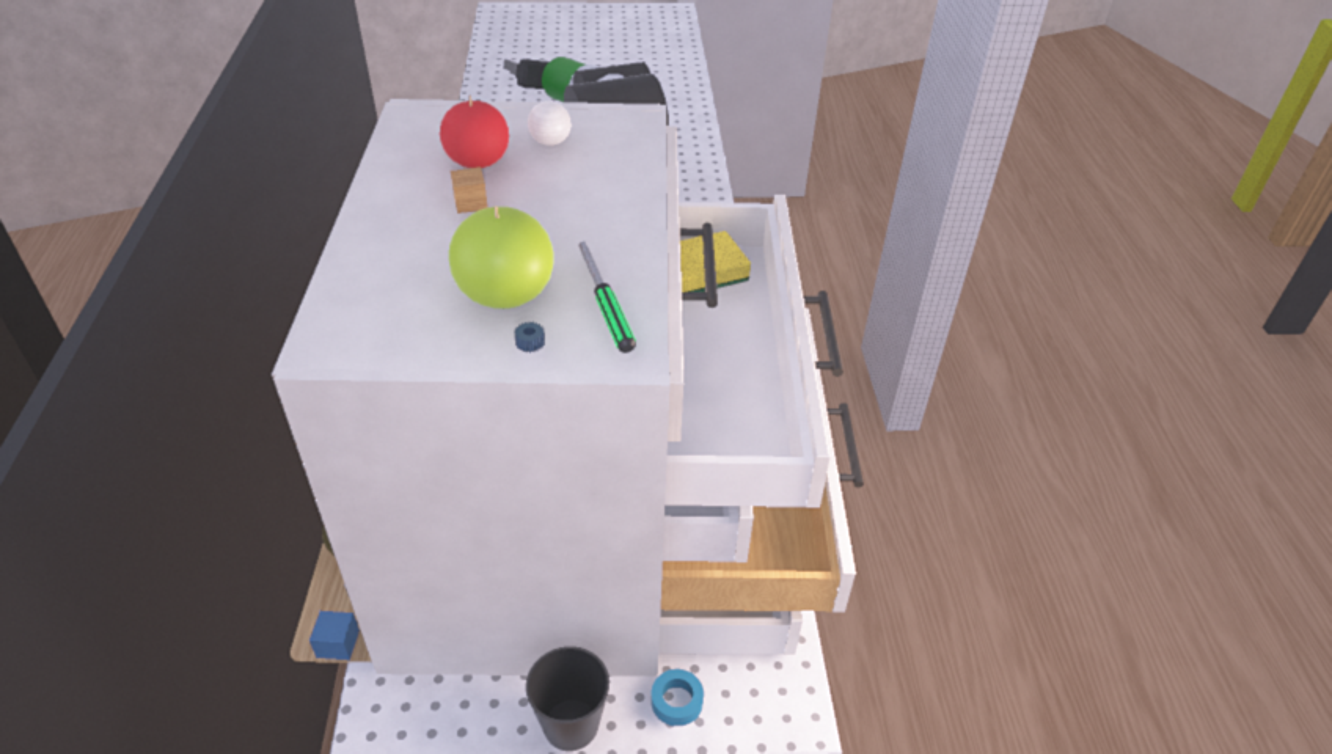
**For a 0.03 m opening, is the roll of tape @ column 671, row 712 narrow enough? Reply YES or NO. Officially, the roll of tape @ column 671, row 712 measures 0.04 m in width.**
NO

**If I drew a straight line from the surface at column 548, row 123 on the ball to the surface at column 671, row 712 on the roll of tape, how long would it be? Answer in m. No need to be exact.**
About 0.45 m

